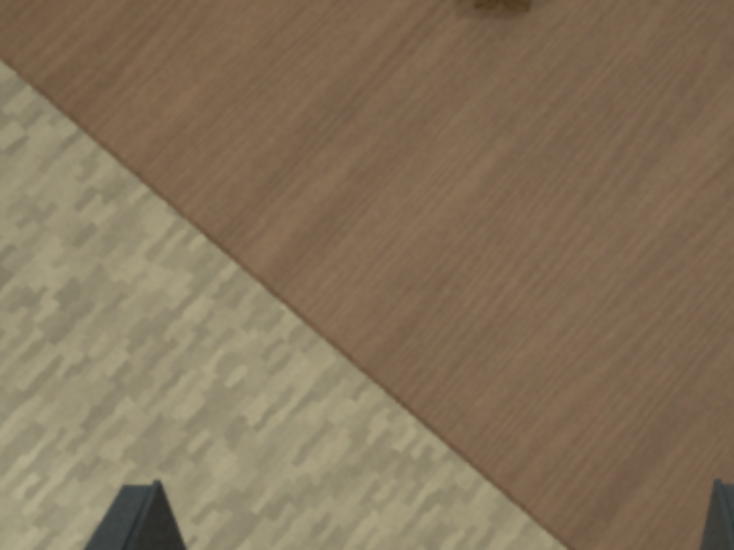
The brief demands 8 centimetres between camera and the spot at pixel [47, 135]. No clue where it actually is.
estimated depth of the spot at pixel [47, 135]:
104 centimetres
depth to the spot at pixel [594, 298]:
35 centimetres
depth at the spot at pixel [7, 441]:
99 centimetres
